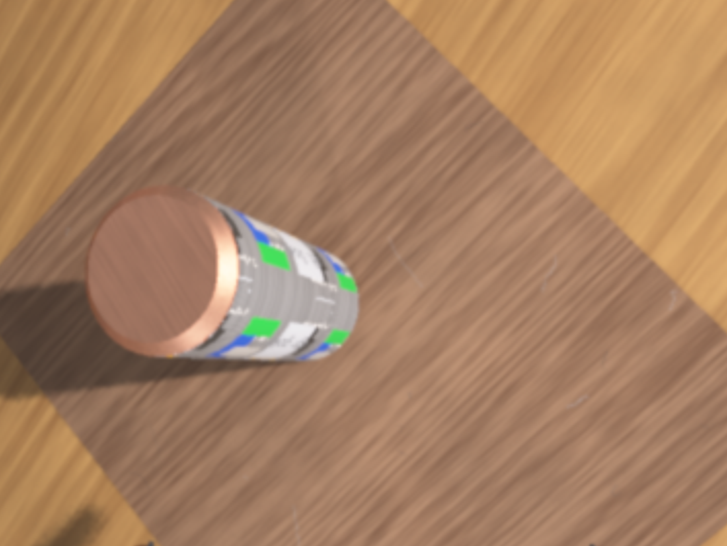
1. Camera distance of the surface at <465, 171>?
Along the camera's viewing axis, the surface at <465, 171> is 13.6 in out.
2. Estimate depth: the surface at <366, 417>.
The scene depth at the surface at <366, 417> is 13.6 in.
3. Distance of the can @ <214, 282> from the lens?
The can @ <214, 282> is at a depth of 8.9 in.
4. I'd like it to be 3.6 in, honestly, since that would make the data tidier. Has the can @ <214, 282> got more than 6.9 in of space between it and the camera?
Yes
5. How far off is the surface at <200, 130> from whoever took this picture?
Seen from the camera, the surface at <200, 130> lies at a depth of 15.2 in.
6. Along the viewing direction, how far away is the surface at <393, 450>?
The range from the camera to the surface at <393, 450> is 13.4 in.
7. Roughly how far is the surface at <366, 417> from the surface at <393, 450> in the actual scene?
Going straight from the surface at <366, 417> to the surface at <393, 450> covers 0.8 in.
